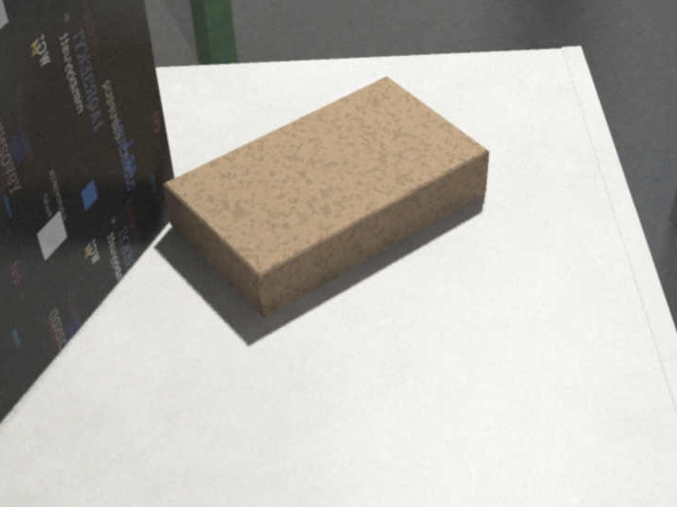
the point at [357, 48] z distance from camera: 99.2 inches
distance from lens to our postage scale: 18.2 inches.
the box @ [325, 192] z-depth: 17.5 inches
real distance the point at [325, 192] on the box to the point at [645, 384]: 5.4 inches
